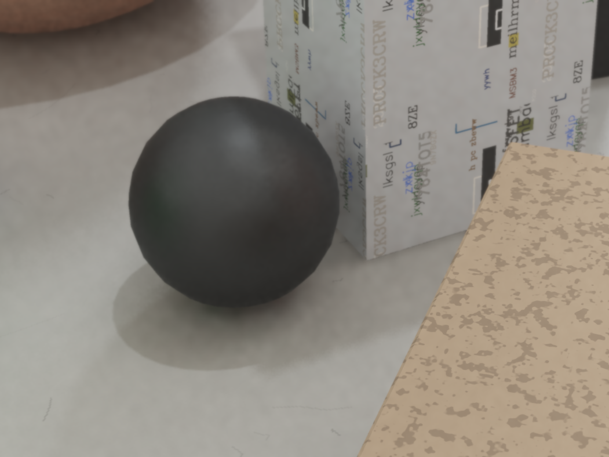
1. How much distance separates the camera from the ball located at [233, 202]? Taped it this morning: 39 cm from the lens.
39 cm
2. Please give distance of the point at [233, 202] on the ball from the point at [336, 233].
approximately 7.1 cm
